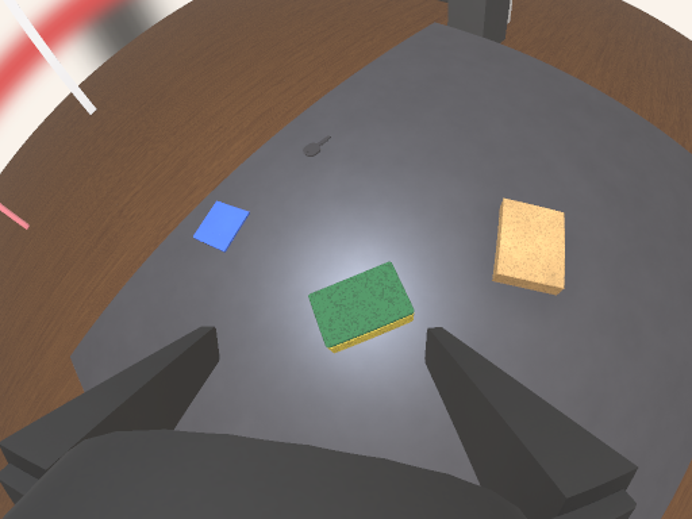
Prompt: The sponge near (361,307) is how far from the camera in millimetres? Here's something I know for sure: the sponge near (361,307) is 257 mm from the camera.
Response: 257 mm.

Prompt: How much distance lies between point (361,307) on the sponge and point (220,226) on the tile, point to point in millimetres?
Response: Approx. 190 mm.

